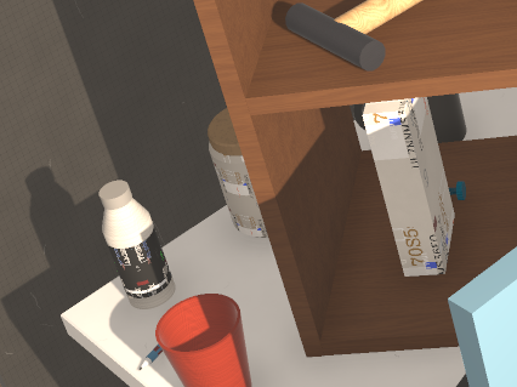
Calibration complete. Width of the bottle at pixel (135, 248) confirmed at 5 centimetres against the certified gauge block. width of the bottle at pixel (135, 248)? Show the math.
Real size ≈ 5.0 cm (as stated)
Answer: 5.0 cm
